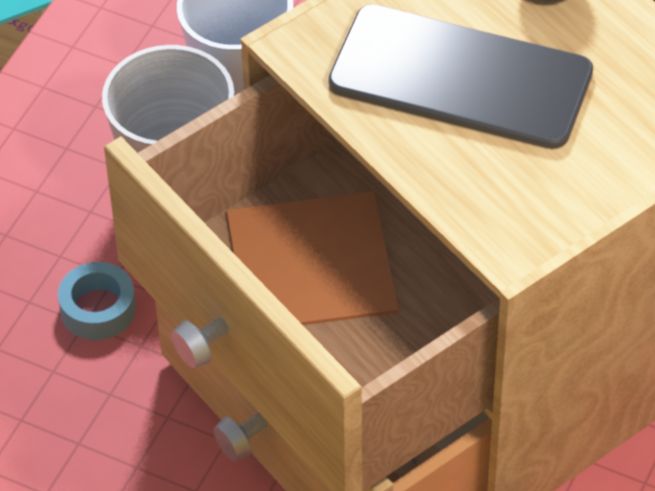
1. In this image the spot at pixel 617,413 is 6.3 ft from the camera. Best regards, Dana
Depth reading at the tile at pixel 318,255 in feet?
6.2
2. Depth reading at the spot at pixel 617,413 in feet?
6.3
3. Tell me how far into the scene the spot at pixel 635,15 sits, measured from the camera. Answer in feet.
6
